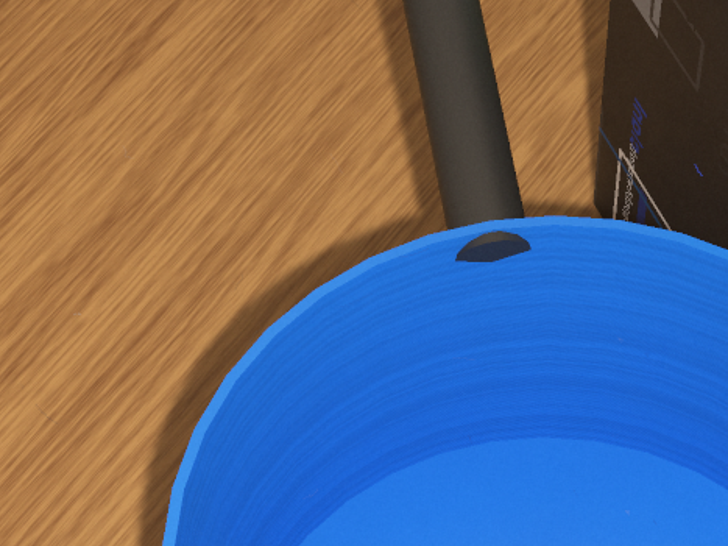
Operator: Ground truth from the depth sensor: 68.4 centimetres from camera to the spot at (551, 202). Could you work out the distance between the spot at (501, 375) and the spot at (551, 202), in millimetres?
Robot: Approx. 92 mm
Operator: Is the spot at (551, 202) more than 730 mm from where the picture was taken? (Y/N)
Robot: N
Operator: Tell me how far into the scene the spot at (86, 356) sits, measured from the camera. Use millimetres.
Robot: Approx. 660 mm
